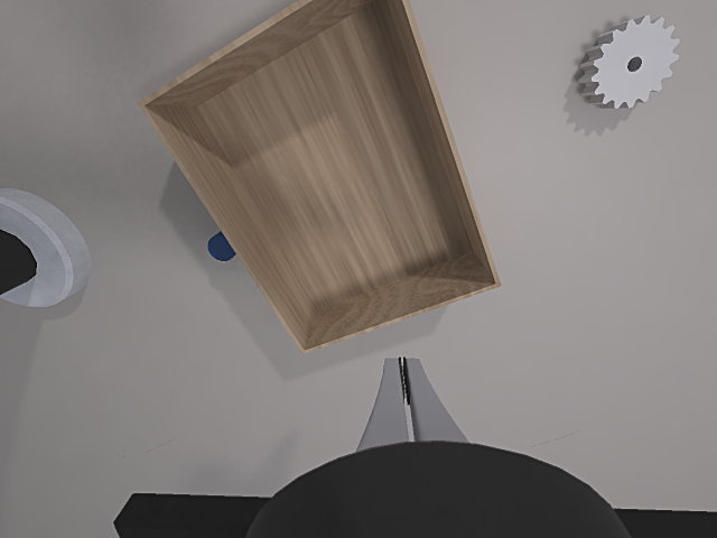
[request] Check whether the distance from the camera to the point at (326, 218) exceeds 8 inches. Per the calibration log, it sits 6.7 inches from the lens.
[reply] No
